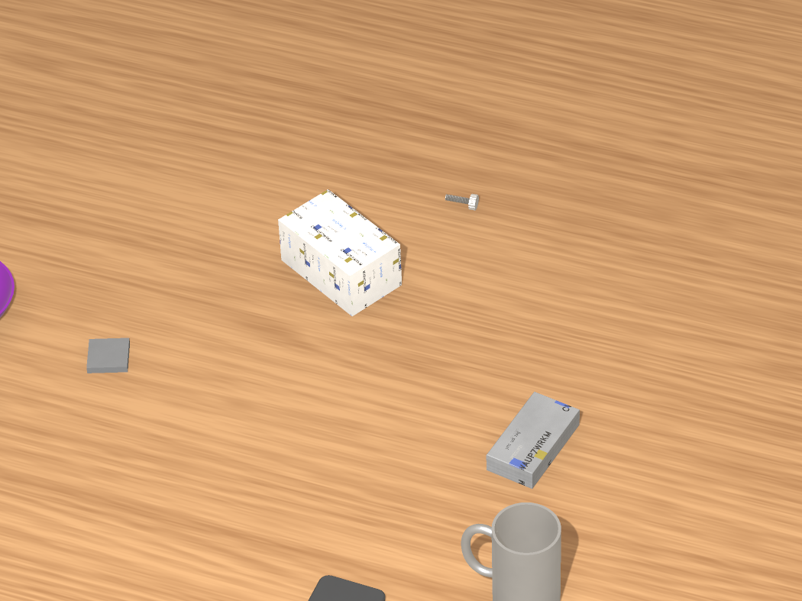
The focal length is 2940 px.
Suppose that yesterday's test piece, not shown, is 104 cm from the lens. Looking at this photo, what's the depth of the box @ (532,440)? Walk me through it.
Real span ≈ 6.3 cm
Opposite edges: (510, 423), (555, 456)
Span in the image = sqrt((555 - 510)^2 + (456 - 423)^2) = 56 px
Depth = focal length * real span / span in the image = 2940 * 6.3 / 56 = 330.8 cm
